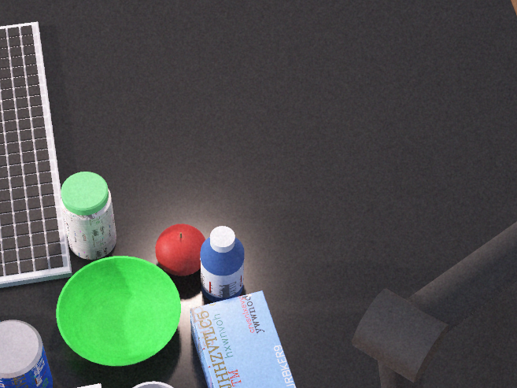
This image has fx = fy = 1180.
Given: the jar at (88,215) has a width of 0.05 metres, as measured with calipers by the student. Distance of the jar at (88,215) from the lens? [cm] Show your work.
Real span = 5.0 cm (from the question)
Edge pixels: (64, 220), (112, 210)
Span in the image = √((112 − 64)² + (220 − 210)²) = 49 px
Depth = focal length × real span ÷ span in the image = 1180 × 5.0 ÷ 49 = 120.4 cm
